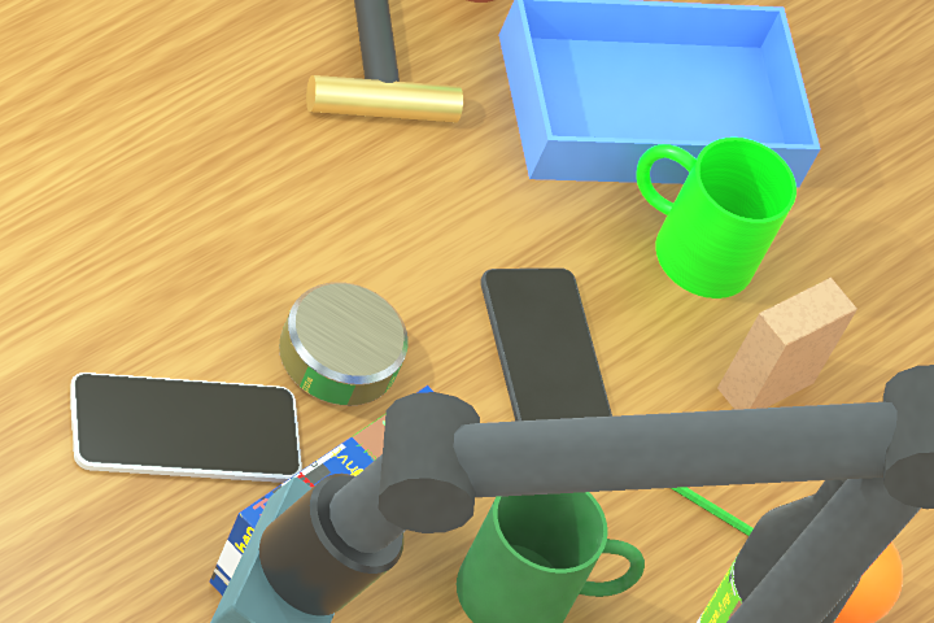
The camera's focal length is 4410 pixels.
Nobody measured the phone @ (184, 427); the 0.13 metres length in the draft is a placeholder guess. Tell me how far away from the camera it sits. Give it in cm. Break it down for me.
True size ≈ 15.5 cm
Endpoints: (72, 420), (297, 434)
Apparent size = √((297 - 72)² + (434 - 420)²) = 225 px
Depth = focal length · true size / apparent size = 4410 · 15.5 / 225 = 303.8 cm
